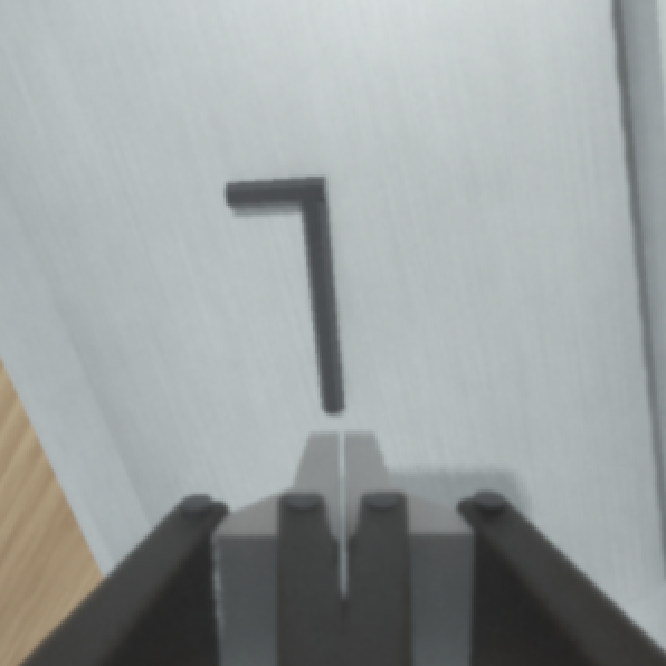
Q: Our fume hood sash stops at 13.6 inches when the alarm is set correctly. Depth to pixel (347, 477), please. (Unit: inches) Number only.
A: 4
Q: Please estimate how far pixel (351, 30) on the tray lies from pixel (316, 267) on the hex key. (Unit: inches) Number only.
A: 2.6
